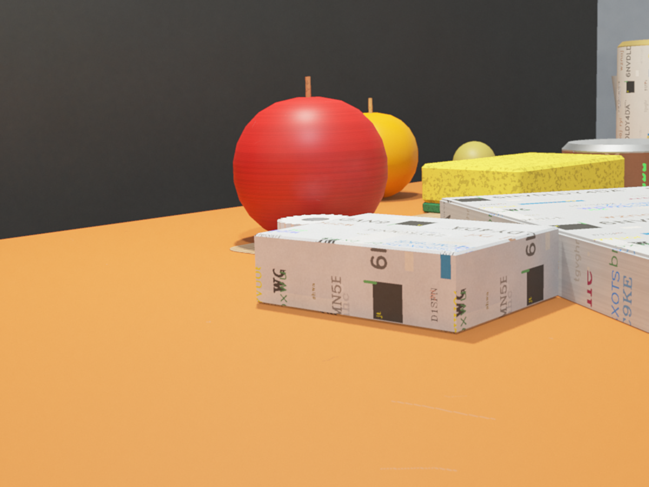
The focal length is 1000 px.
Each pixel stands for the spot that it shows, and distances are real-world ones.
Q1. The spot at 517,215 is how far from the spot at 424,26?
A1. Approx. 0.712 meters.

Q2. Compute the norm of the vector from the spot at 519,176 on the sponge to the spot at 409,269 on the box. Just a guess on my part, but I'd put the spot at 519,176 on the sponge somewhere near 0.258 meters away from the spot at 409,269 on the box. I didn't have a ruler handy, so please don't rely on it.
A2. Approx. 0.259 meters.

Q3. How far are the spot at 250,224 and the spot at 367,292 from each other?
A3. Approx. 0.263 meters.

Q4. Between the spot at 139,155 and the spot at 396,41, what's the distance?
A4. Approx. 0.348 meters.

